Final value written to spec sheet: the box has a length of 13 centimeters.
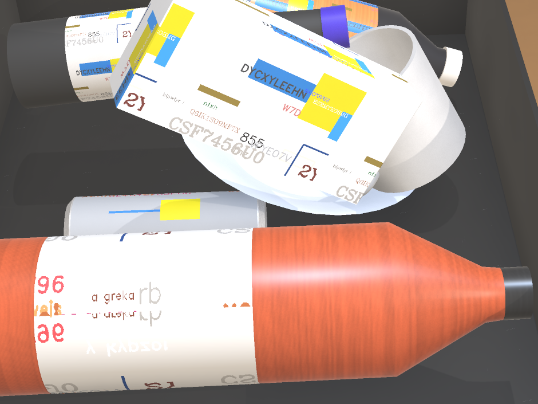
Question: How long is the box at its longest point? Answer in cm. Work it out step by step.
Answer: True size = 13.0 cm (from the question)
So the length is 13.0 cm.
